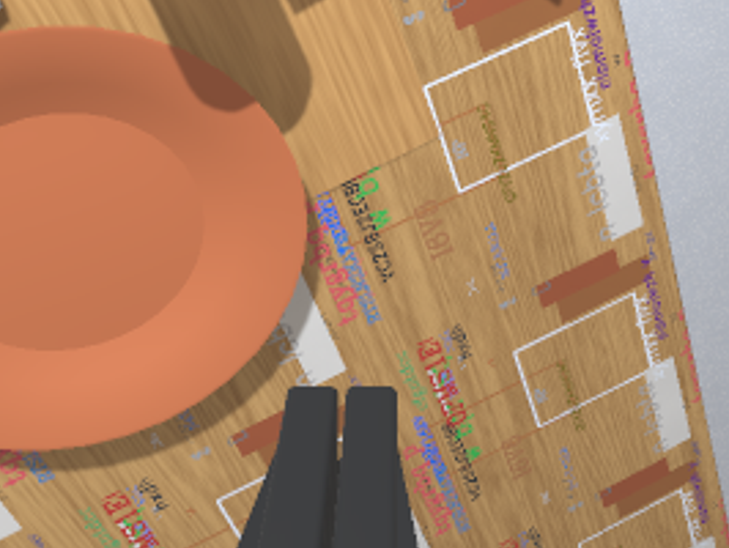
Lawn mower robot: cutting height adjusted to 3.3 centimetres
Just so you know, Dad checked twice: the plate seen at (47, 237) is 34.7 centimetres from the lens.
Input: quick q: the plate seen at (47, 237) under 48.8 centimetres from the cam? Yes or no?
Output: Yes.
